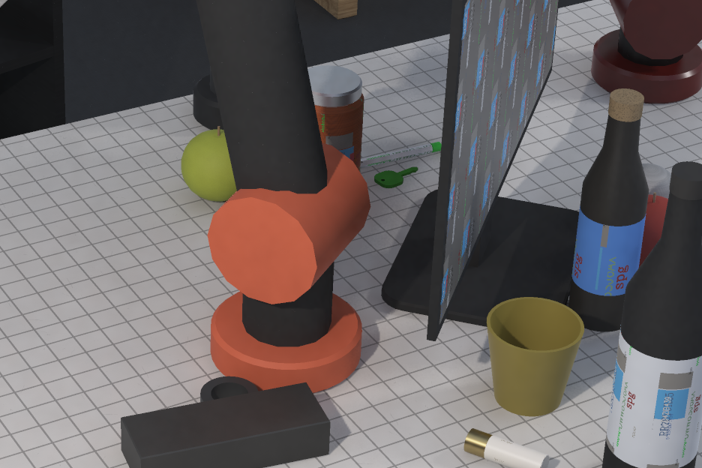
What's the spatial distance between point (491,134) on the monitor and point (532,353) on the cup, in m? My estimate is 0.21 m.
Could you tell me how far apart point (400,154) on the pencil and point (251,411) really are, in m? roughly 0.51 m
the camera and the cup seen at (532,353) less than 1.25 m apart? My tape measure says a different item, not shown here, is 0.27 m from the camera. Nope
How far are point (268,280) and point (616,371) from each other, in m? Around 0.31 m.
